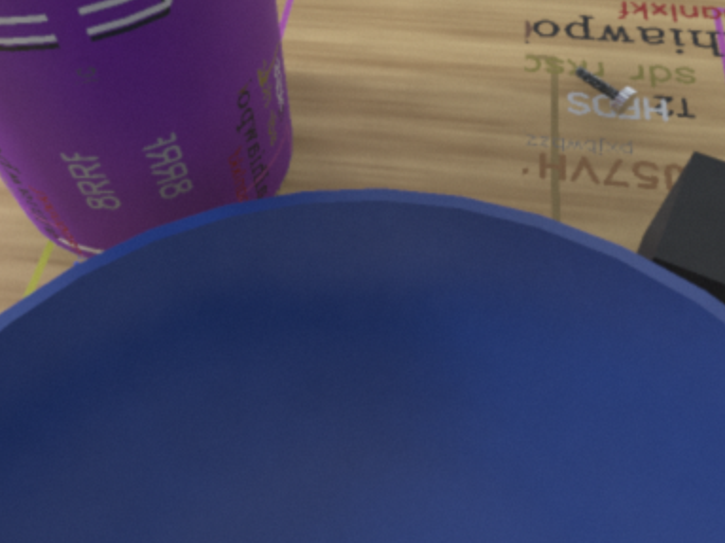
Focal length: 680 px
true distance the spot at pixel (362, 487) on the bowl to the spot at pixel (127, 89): 8.7 centimeters
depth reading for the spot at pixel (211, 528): 13.1 centimeters
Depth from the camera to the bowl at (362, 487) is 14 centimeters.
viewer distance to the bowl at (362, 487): 14 centimeters
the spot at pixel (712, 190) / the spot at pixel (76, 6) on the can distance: 12.7 centimeters
